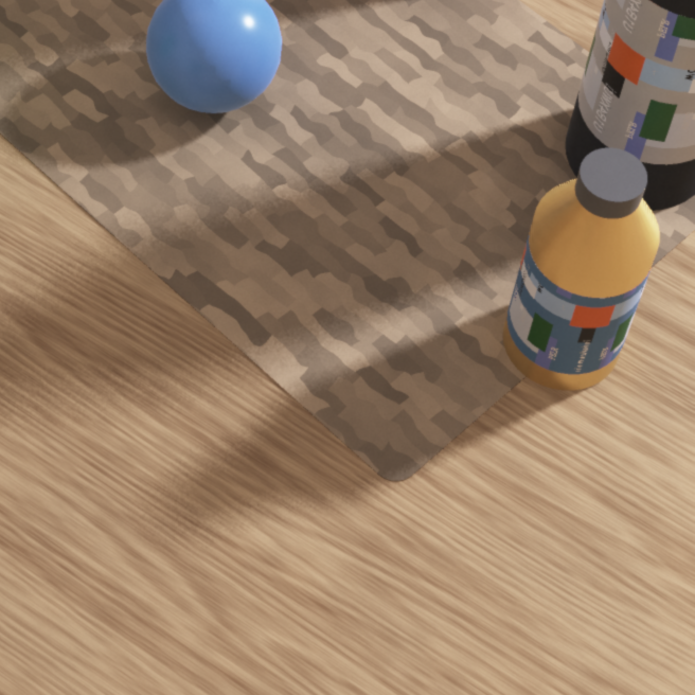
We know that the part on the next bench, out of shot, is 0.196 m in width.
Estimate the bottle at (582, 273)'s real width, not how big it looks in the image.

0.057 m.

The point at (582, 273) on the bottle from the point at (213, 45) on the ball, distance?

0.232 m.

